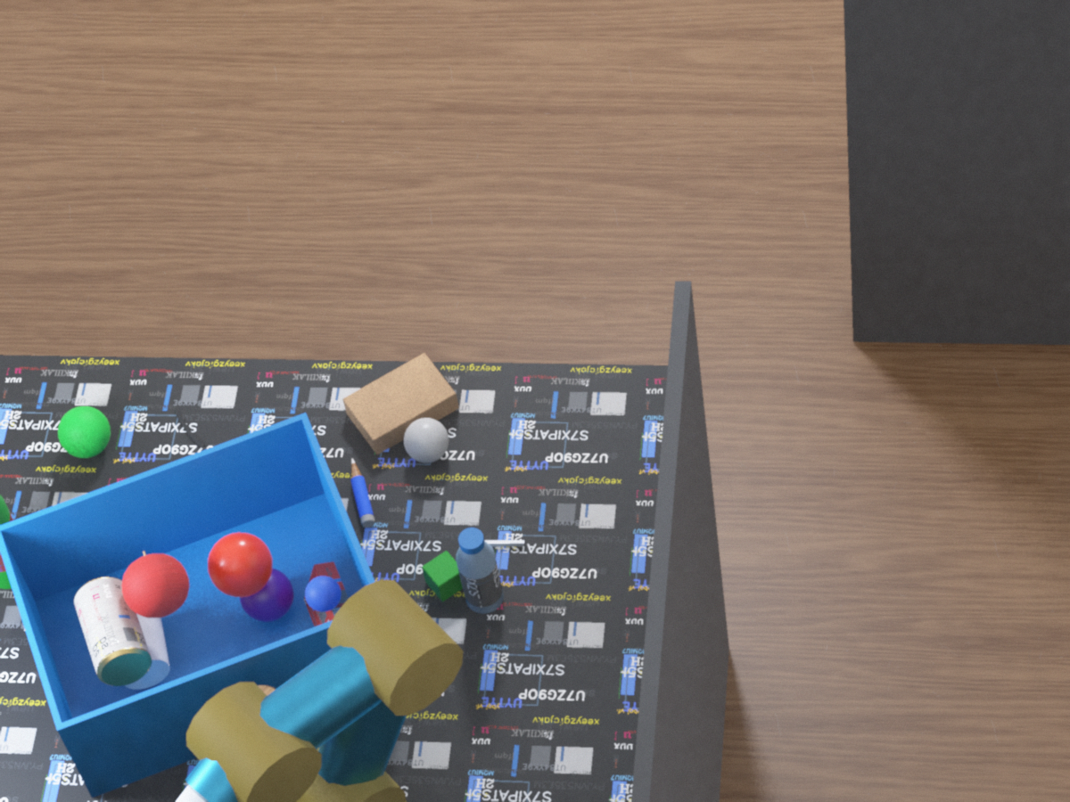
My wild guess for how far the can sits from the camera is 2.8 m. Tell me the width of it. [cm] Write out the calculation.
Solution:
Distance from the camera: about 336.8 cm
Opposite edges: (85, 640), (139, 622)
Size in the image = sqrt((139 - 85)^2 + (640 - 622)^2) = 57 px
Focal length: about 2860 px
Real size = distance from the camera * size in the image / focal length = 336.8 * 57 / 2860 = 6.7 cm
